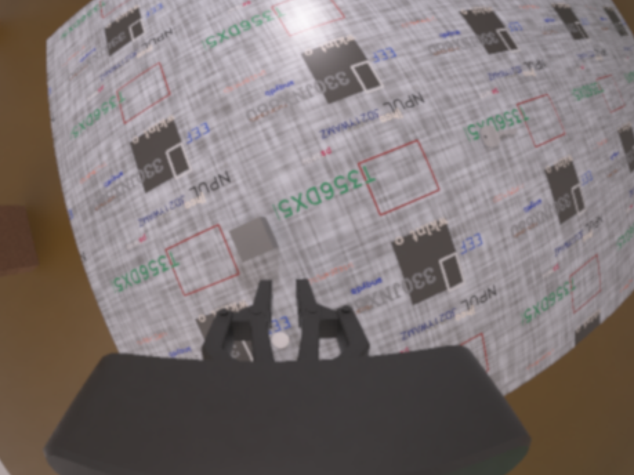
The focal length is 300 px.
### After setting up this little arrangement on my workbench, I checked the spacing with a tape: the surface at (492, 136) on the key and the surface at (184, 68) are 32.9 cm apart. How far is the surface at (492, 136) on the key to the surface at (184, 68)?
The stated value is 32.9 cm.

